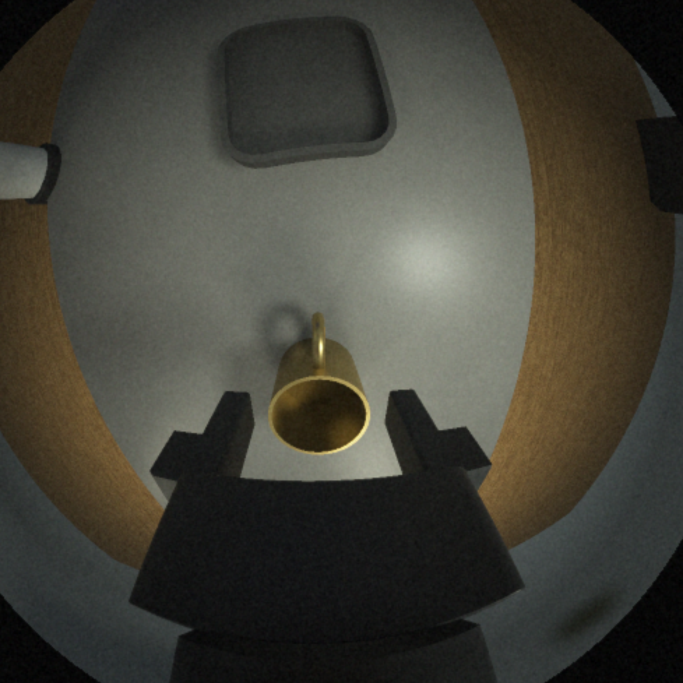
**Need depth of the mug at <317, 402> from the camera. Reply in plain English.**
The camera is 0.278 m from the mug at <317, 402>.

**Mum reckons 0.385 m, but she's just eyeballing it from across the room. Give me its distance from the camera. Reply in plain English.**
Estimated at 0.278 m.

